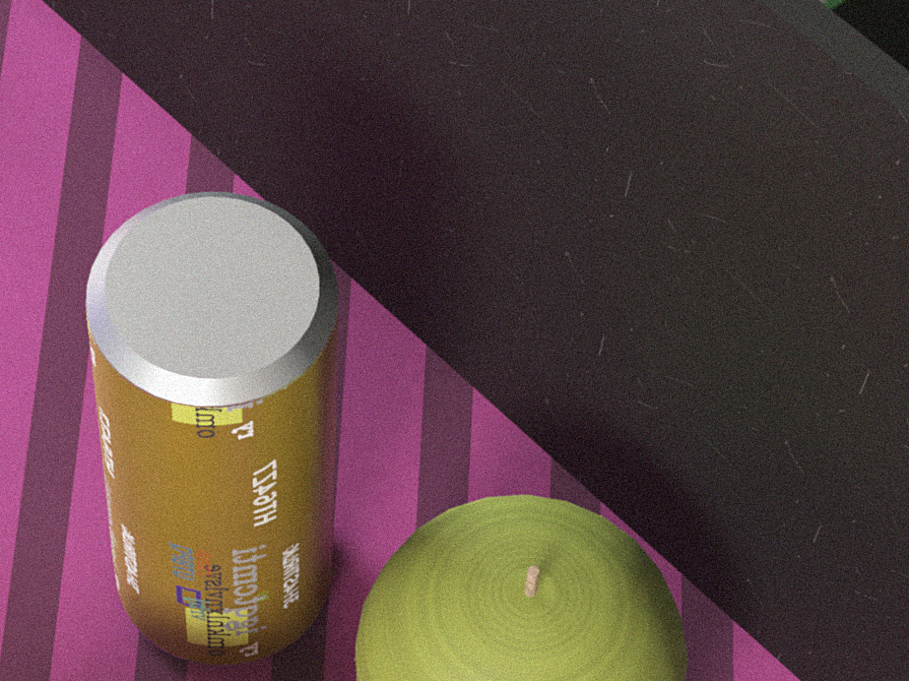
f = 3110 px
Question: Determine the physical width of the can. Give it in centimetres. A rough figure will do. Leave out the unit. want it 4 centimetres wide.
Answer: 5

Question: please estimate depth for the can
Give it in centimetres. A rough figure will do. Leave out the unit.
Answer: 65

